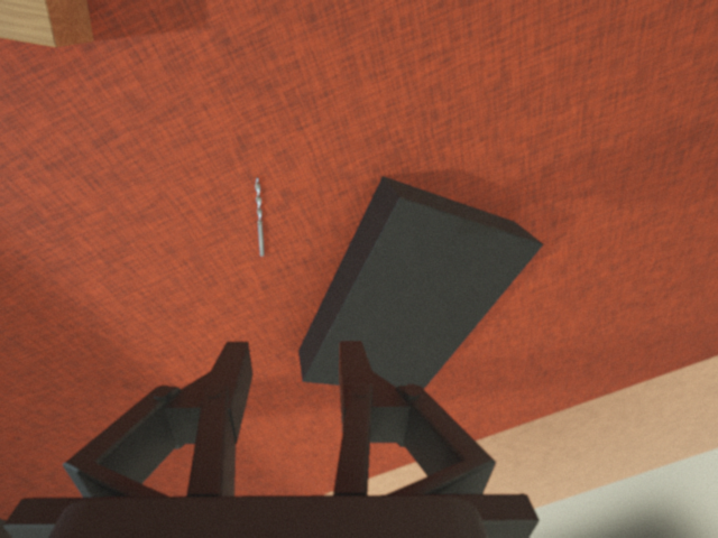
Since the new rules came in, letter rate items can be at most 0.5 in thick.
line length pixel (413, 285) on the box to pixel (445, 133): 3.9 in.
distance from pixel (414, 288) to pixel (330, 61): 5.8 in.
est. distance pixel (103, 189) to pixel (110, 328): 4.4 in.
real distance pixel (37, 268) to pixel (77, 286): 0.9 in.
